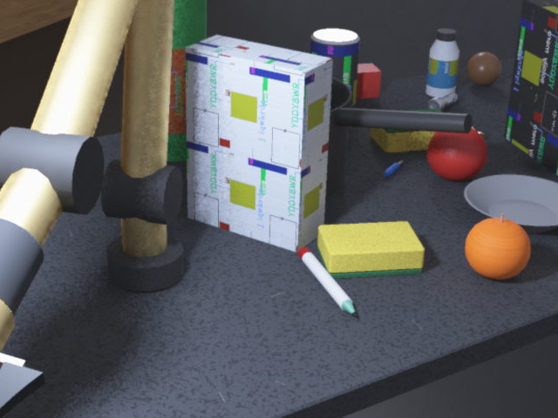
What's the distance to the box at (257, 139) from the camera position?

104.6 cm

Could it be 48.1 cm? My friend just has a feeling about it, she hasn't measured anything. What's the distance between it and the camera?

104.6 cm

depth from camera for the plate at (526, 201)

120.2 cm

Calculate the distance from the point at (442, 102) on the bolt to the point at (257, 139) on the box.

51.6 cm

